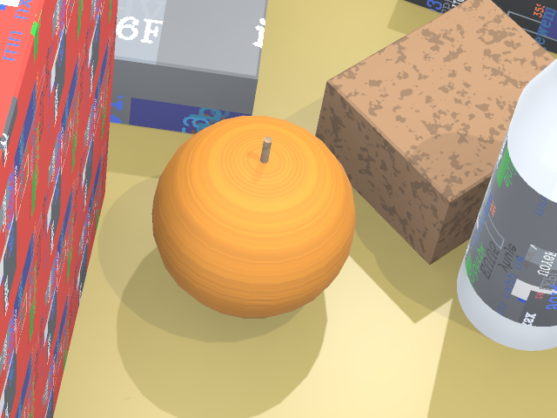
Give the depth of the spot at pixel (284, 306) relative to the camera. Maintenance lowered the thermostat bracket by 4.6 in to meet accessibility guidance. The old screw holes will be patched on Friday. ~22.7 in
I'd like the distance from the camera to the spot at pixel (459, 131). ~24.1 in
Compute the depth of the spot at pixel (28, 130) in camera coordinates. ~15.3 in
